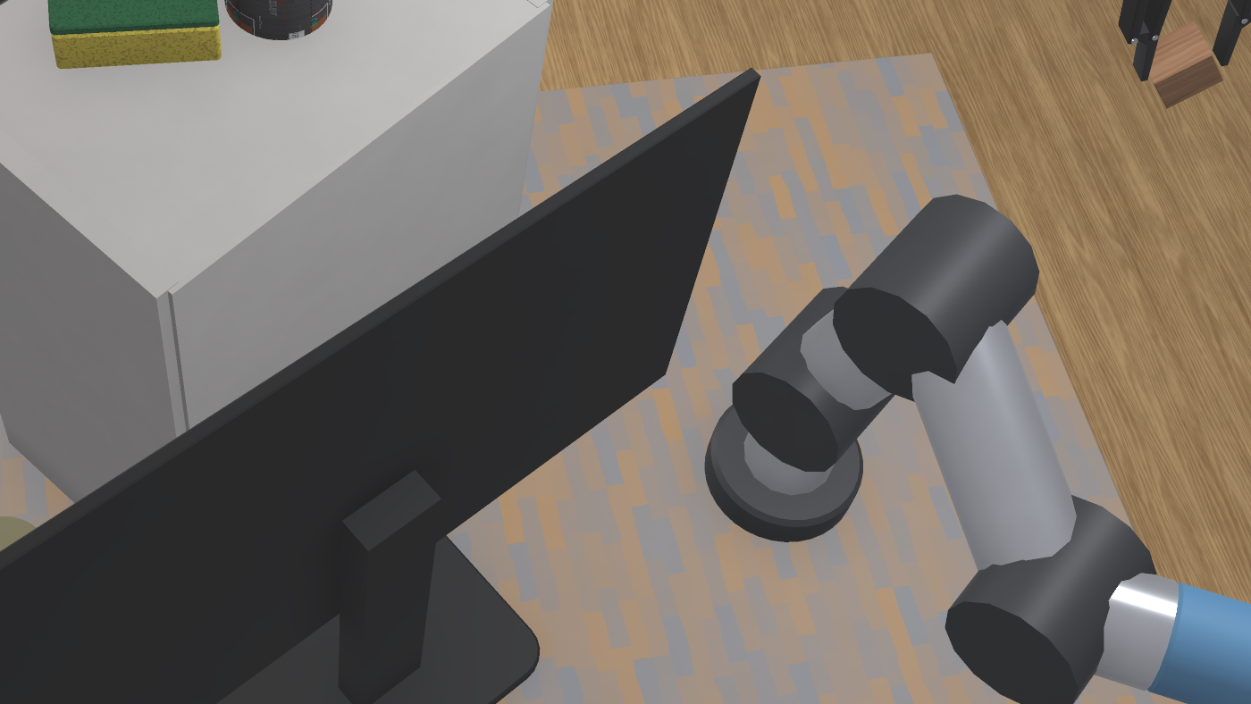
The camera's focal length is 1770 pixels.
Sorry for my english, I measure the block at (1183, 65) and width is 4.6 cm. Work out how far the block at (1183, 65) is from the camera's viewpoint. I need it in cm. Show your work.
Physical size ~ 4.6 cm (your figure)
Endpoints: (1151, 79), (1209, 50)
Size in pixels = sqrt((1209 - 1151)**2 + (79 - 50)**2) = 65 px
Distance = focal length * physical size / size in pixels = 1770 * 4.6 / 65 = 125.3 cm
